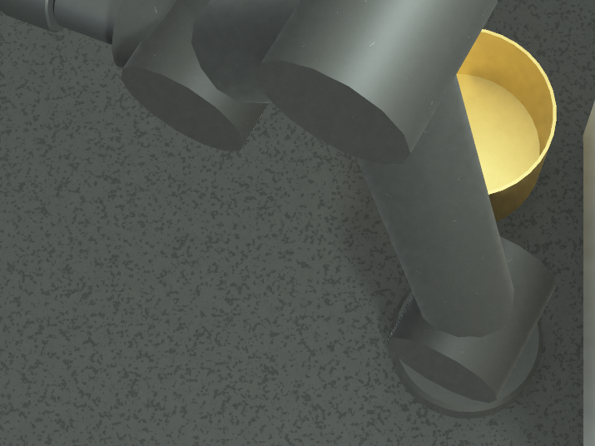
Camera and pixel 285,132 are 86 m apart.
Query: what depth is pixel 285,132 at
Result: I think there's been a mix-up: it looks like 1.496 m, not 86 m.
